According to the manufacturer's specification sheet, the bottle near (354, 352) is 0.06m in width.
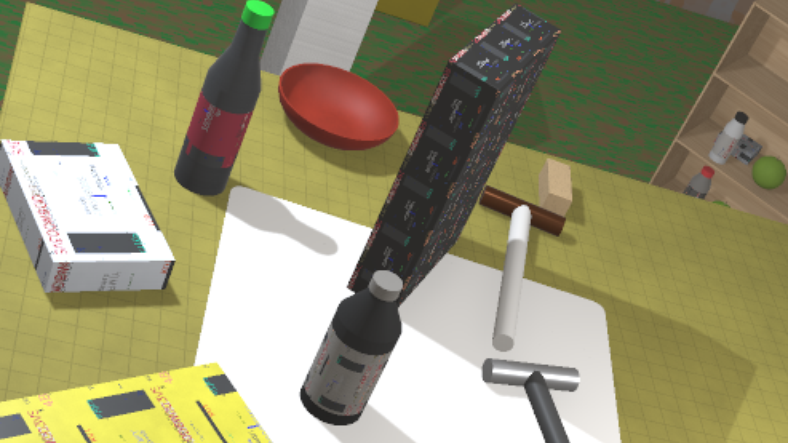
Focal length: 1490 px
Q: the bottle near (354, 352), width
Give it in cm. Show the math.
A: Actual size = 6.0 cm (given)
So the width is 6.0 cm.
